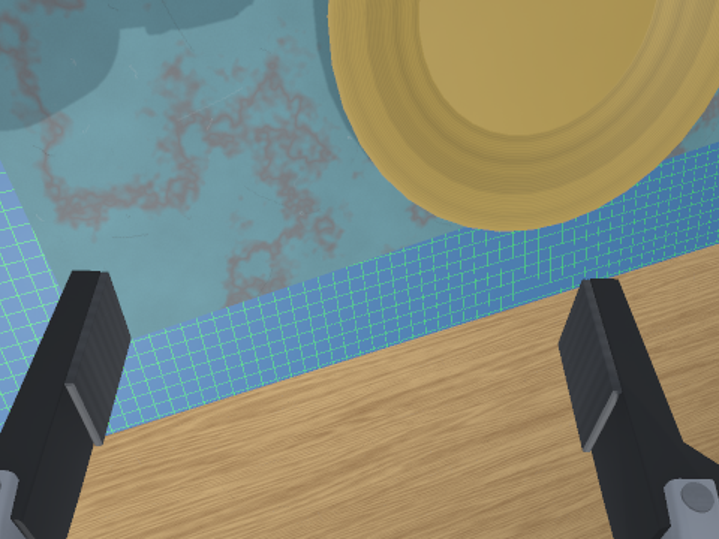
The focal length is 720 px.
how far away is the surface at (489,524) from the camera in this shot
69.3 inches
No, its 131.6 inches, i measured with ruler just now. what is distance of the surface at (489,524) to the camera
131.6 inches
